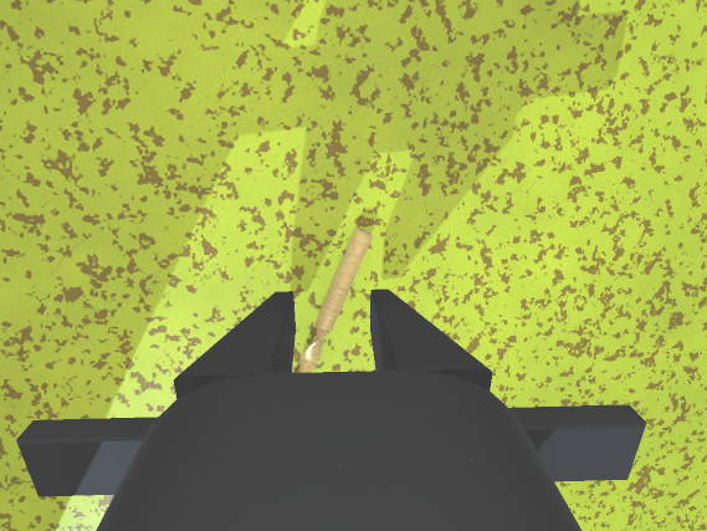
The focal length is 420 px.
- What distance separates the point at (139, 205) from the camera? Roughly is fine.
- Somewhere near 13 cm.
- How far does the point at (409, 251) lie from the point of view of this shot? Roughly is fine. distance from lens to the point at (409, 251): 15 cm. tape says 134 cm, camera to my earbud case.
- From what you told me, 15 cm.
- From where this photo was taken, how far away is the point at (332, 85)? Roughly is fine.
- 13 cm from the camera.
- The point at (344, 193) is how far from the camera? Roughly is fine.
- Depth: 14 cm.
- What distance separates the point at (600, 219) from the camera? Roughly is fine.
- It's 16 cm away.
